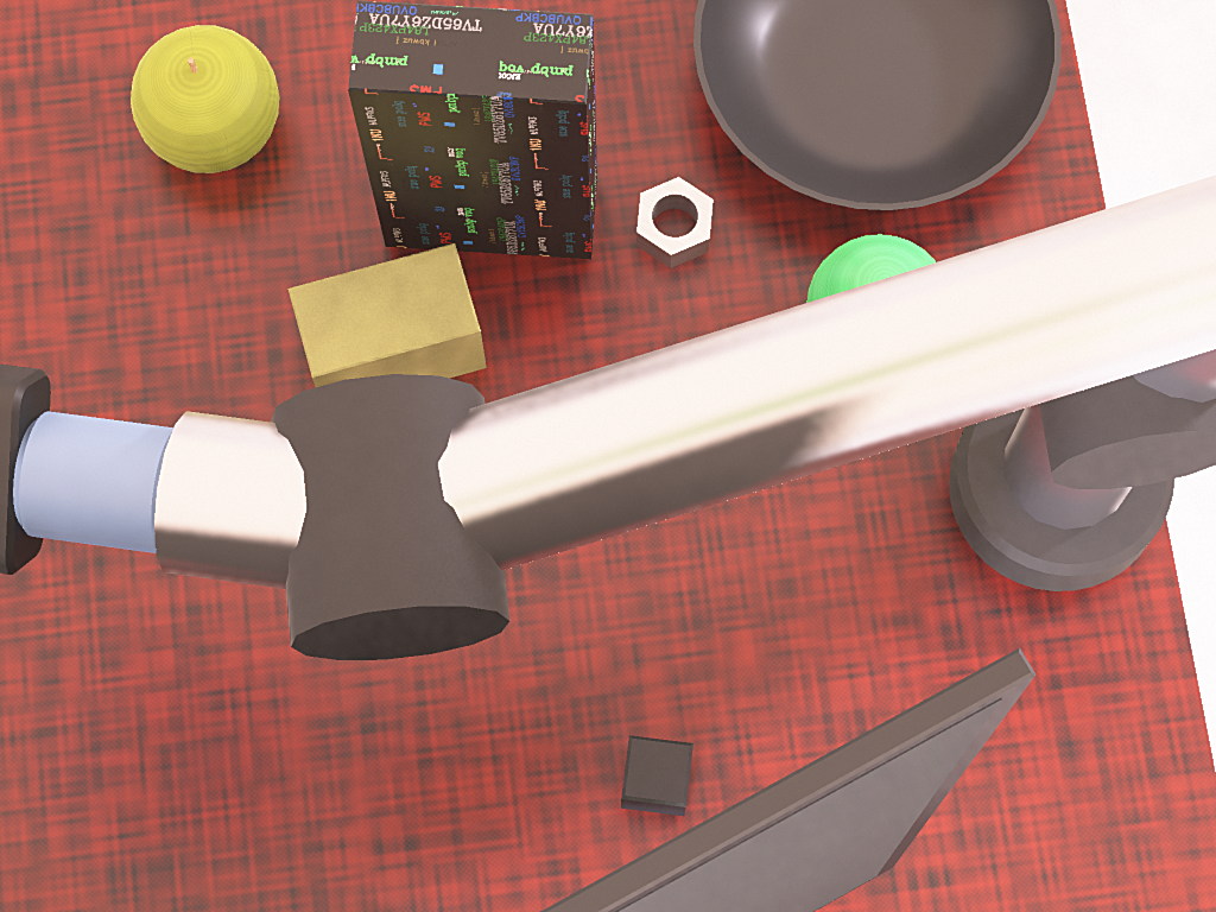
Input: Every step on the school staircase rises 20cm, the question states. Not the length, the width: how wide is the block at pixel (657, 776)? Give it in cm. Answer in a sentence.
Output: Width-wise, the block at pixel (657, 776) comes in at 2.6cm.
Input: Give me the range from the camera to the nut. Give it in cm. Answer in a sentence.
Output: The camera sees the nut at a depth of 115.5cm.
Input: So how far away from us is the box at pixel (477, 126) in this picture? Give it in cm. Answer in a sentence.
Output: The camera is separated from the box at pixel (477, 126) by 102.6cm.
